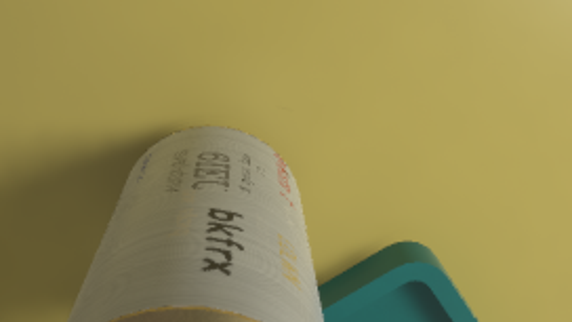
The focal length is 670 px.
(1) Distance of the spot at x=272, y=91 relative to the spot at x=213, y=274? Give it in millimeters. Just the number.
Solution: 107
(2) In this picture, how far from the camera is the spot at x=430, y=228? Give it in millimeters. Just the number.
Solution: 262
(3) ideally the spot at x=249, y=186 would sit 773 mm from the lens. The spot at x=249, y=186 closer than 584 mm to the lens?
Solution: yes
